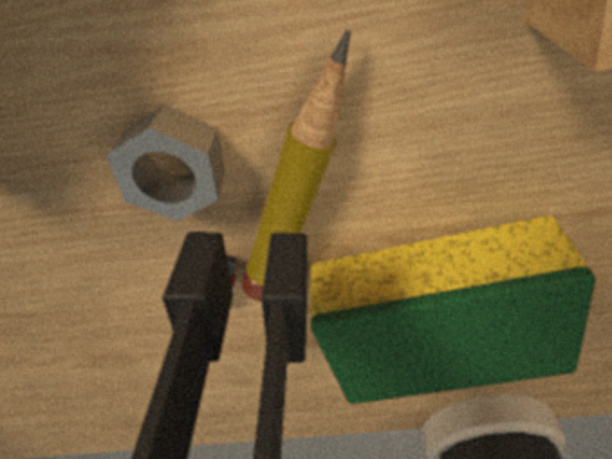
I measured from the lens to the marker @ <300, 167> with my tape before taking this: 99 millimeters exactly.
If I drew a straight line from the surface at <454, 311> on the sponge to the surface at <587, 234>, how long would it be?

54 millimeters

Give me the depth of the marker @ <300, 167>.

99 millimeters

